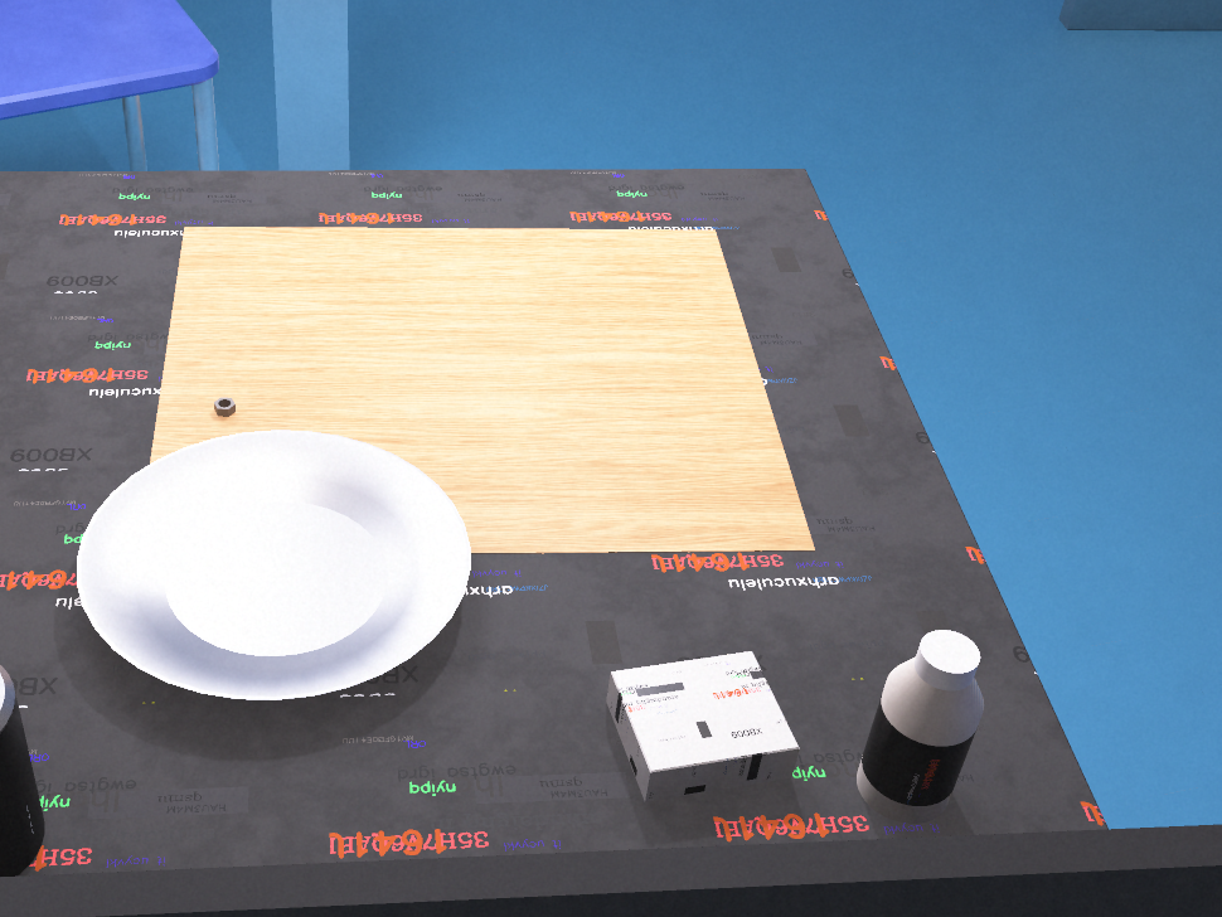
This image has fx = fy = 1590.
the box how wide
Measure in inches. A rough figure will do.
4 inches
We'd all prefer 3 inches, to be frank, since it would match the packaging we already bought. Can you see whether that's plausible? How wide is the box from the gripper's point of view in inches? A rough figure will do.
4 inches
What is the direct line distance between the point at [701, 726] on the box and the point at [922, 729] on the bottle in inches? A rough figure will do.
5 inches
